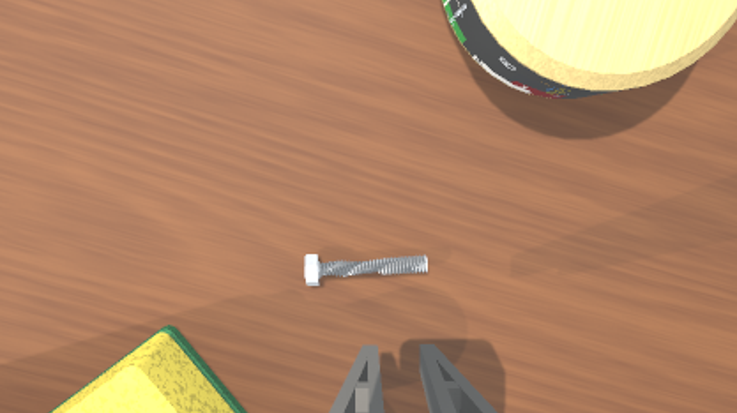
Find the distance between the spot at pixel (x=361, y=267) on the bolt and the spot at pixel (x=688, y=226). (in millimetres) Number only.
116
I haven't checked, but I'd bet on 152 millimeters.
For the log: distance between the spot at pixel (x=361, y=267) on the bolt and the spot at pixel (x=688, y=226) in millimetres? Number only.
116
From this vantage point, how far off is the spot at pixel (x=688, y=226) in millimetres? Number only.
182
